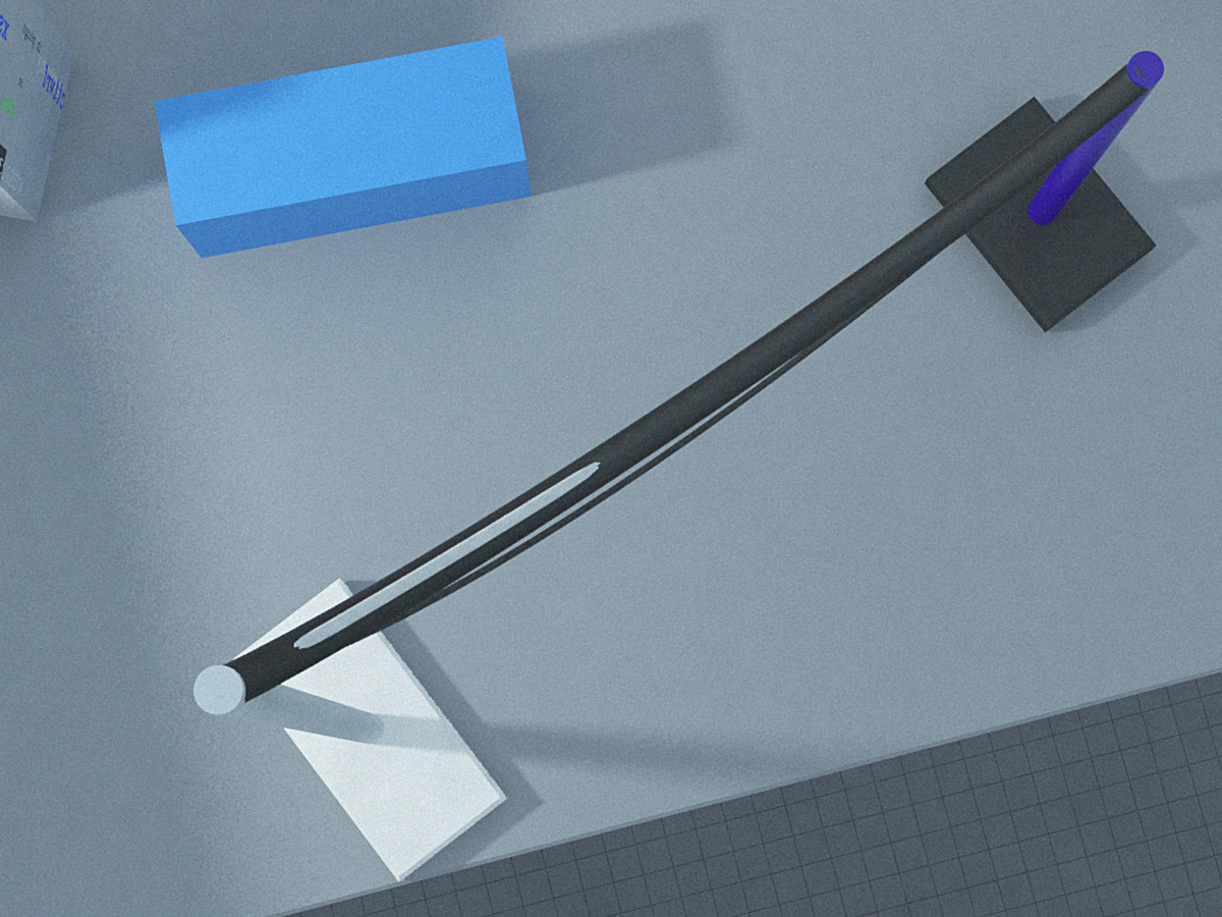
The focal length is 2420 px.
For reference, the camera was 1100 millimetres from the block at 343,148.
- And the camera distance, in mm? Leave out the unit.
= 1100
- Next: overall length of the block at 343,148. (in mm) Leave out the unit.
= 161
